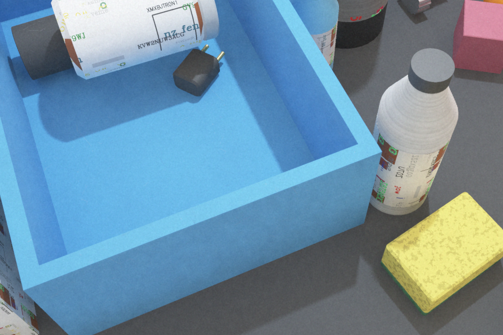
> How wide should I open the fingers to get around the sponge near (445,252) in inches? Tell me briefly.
It's about 2.4 in across.
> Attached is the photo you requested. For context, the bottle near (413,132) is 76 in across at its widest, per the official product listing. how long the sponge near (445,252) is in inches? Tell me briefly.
Looks like 3.7 in.
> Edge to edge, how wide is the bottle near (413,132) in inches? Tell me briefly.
76 in can't be right. It looks like about 2.3 in.
